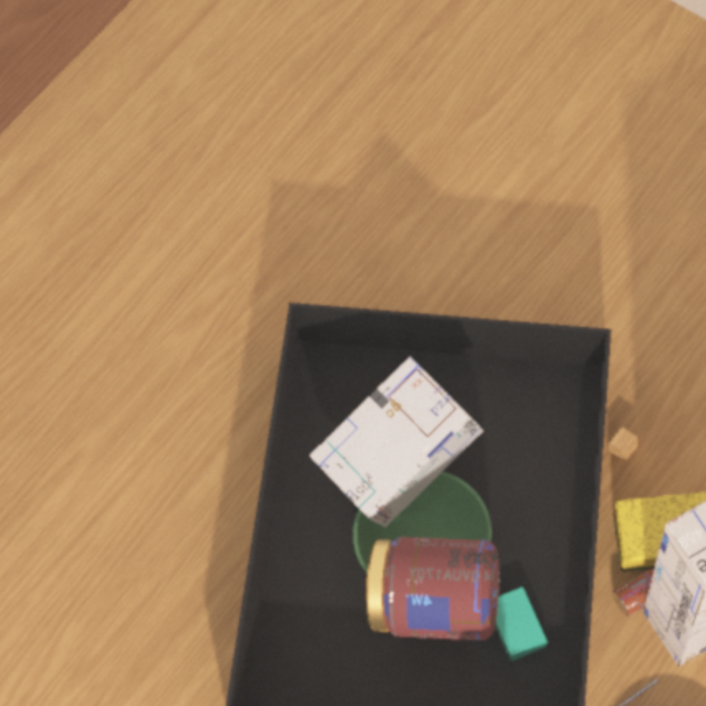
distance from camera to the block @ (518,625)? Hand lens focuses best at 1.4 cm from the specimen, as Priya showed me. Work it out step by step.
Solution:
Physical span ≈ 3.5 cm
Opposite edges: (498, 632), (534, 616)
Span in the image = √((534 − 498)² + (632 − 616)²) = 39 px
Focal length ≈ 1780 px
Depth = focal length × physical span ÷ span in the image = 1780 × 3.5 ÷ 39 = 159.7 cm
